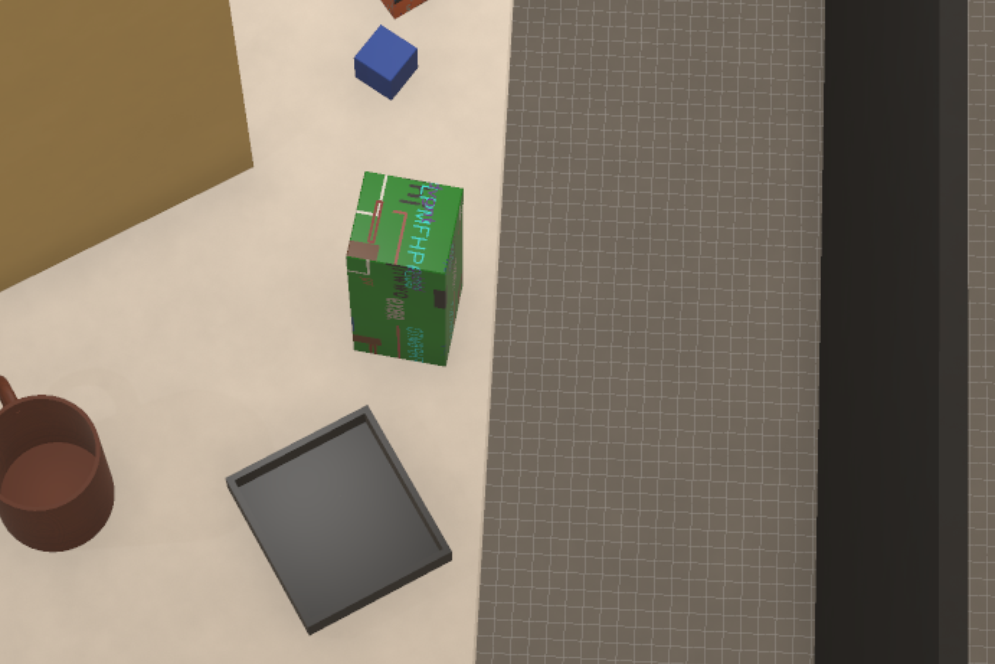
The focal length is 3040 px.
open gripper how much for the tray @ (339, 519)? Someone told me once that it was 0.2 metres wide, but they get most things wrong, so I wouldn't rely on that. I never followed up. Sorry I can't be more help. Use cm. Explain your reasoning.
Distance: about 219.2 cm
Opposite edges: (266, 558), (410, 479)
Apparent size = sqrt((410 - 266)^2 + (558 - 479)^2) = 164 px
Real size = distance * apparent size / focal length = 219.2 * 164 / 3040 = 11.8 cm
